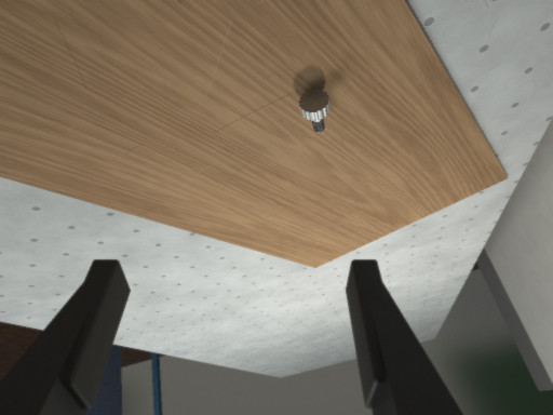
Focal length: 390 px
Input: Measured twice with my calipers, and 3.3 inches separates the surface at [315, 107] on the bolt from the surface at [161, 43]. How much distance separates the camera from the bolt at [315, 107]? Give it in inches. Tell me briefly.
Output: 8.4 inches.
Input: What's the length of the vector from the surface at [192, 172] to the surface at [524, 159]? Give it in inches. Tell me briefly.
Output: 11.3 inches
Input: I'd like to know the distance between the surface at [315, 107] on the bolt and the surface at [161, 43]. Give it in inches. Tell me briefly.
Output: 3.3 inches
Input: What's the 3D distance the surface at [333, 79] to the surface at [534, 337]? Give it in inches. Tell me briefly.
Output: I get 53.8 inches.
